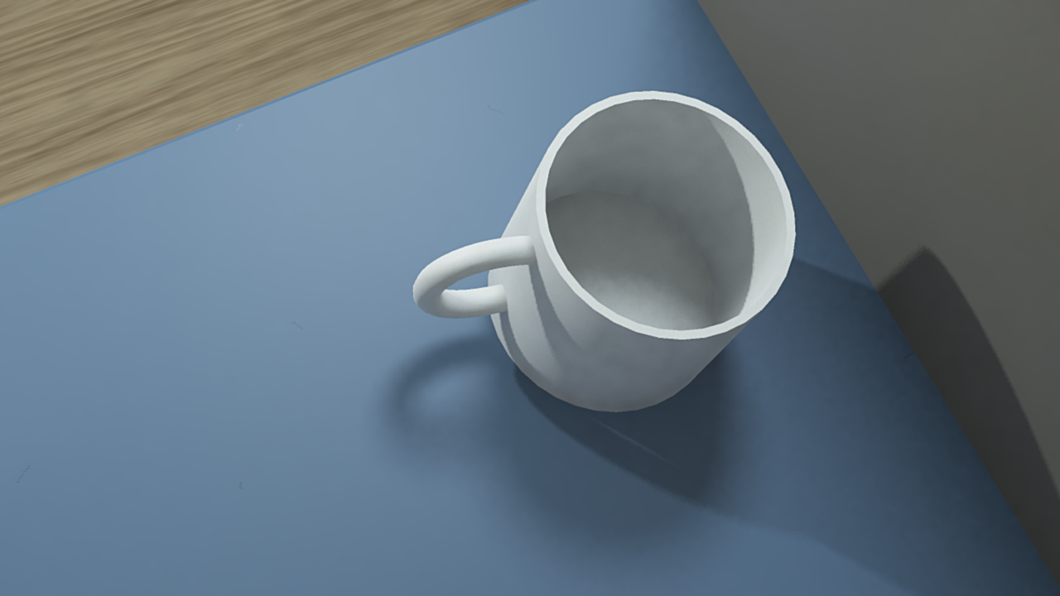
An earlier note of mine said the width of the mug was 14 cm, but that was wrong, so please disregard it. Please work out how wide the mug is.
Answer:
About 11.9 cm
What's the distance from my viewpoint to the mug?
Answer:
About 65.3 cm
